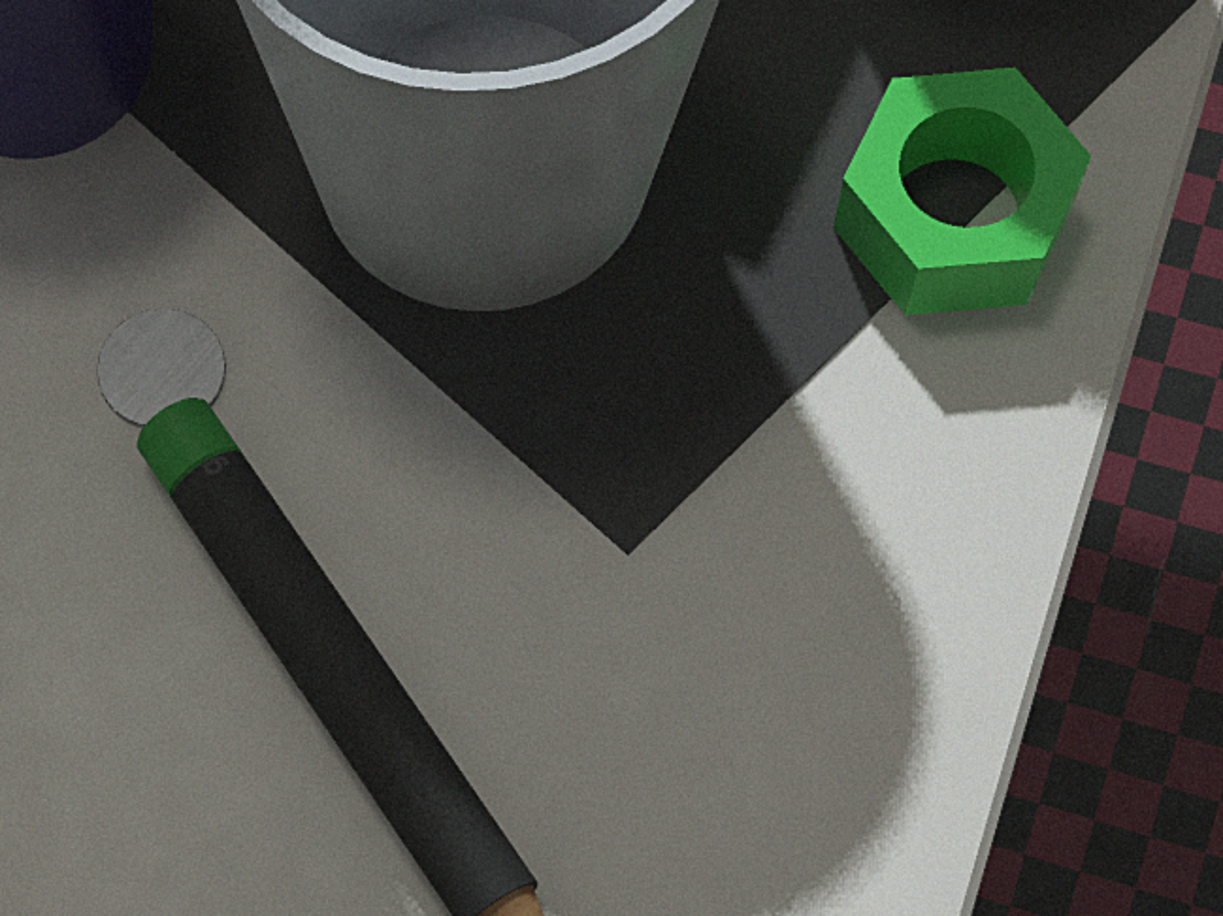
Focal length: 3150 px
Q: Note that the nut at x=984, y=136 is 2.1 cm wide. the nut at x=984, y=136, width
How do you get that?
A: Real size = 2.1 cm (given)
No estimate is needed, so the answer is 2.1 cm.
